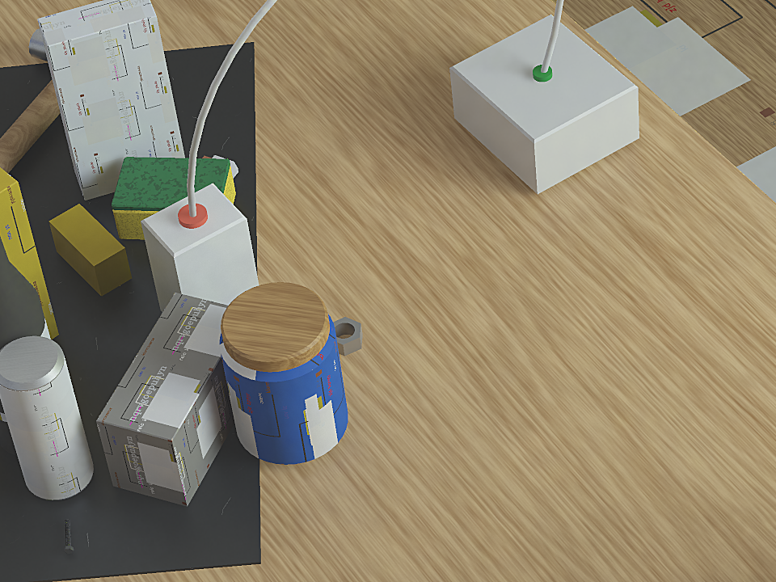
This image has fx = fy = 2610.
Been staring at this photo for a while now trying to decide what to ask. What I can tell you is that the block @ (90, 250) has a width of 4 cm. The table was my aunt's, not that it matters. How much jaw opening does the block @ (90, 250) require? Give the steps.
True size ≈ 4.0 cm (given)
So the width is 4.0 cm.
